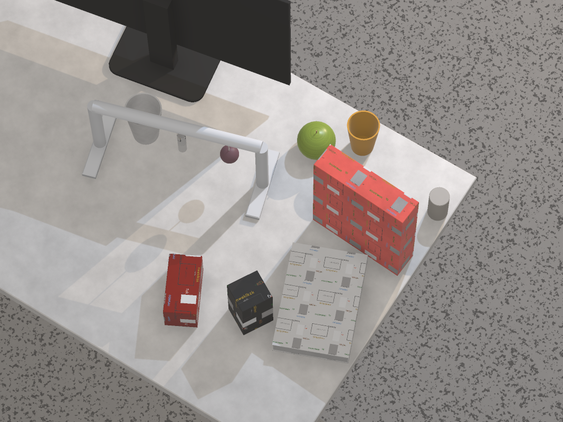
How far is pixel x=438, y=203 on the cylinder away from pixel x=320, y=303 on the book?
0.32 m
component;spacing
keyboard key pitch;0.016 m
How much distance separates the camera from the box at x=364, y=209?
4.76 m
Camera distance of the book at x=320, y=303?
4.88 m
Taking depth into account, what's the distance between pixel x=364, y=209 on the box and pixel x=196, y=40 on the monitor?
0.56 m
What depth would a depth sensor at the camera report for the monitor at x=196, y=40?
5.02 m
